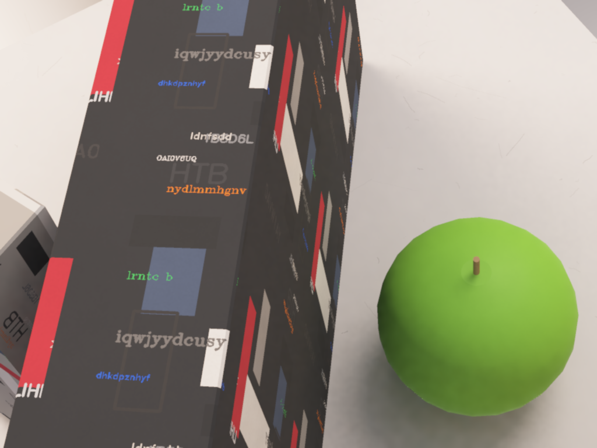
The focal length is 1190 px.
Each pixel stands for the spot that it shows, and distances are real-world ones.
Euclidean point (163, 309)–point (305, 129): 5 inches
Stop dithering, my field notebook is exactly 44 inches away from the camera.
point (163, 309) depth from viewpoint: 13 inches
